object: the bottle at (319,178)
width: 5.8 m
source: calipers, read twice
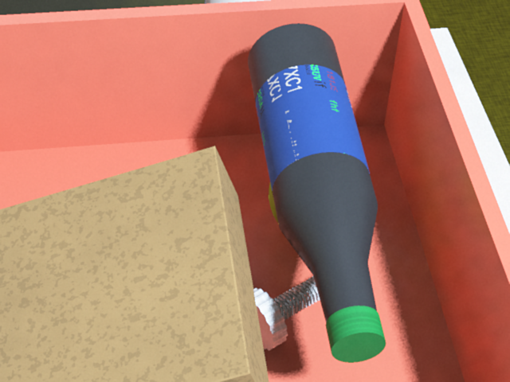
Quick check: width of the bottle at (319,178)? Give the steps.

5.8 m can't be right, so I'll go by the picture.
Depth ~ 63.8 cm
Opposite edges: (275, 205), (371, 181)
Apparent size = sqrt((371 - 275)**2 + (205 - 181)**2) = 99 px
Focal length ~ 1090 px
Real size = depth * apparent size / focal length = 63.8 * 99 / 1090 = 5.8 cm
